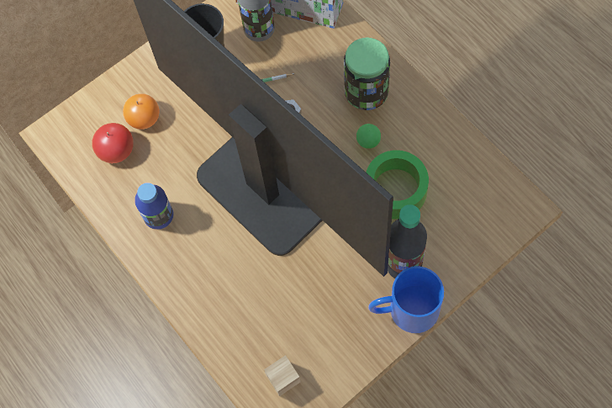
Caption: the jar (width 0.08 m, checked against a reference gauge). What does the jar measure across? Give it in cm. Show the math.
Real size = 8.0 cm, as given
So the width is 8.0 cm.
